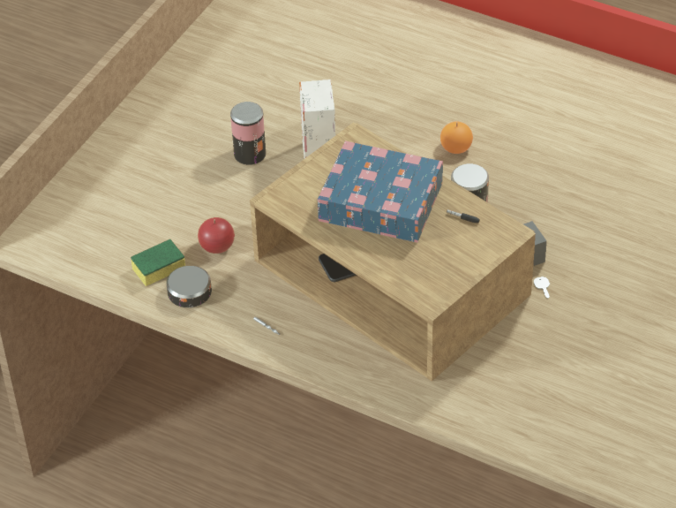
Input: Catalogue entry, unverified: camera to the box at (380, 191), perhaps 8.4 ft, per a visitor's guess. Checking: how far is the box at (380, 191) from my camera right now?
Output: around 11.7 ft
